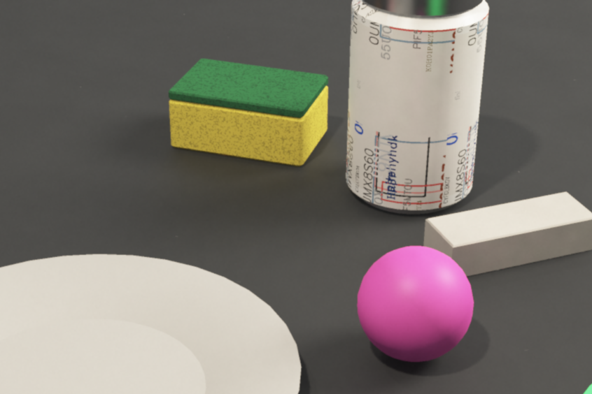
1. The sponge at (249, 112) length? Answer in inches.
4 inches.
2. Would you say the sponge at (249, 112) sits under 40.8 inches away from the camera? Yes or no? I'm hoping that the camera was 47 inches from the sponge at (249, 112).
Yes.
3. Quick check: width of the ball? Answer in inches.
2.2 inches.
